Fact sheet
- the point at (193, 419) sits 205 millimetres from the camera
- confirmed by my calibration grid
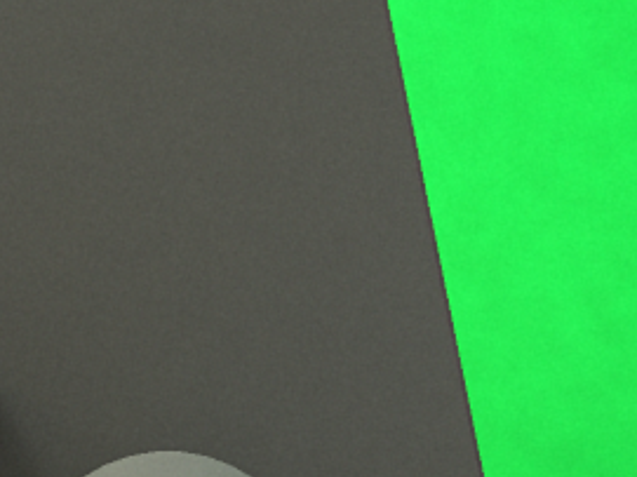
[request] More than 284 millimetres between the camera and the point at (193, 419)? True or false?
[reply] False.
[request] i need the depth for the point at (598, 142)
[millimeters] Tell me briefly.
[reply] Seen from the camera, the point at (598, 142) lies at a depth of 1084 millimetres.
